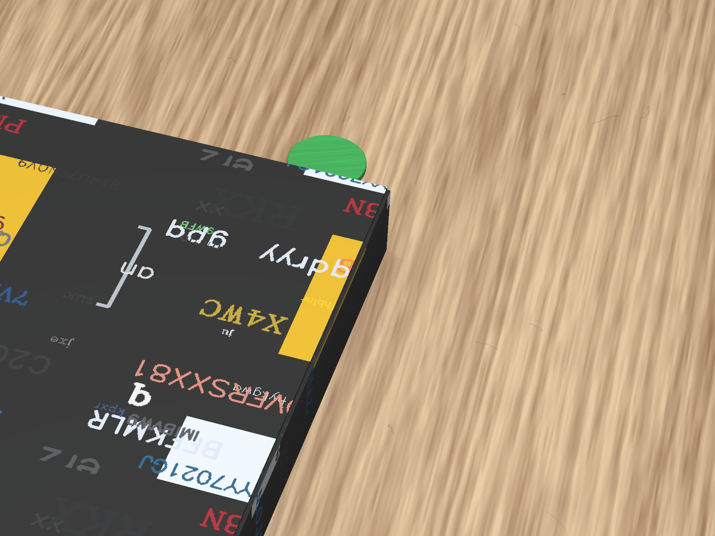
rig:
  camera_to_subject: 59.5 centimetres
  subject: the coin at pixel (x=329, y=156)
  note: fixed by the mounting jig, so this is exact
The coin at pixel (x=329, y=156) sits 59.5 centimetres from the camera.
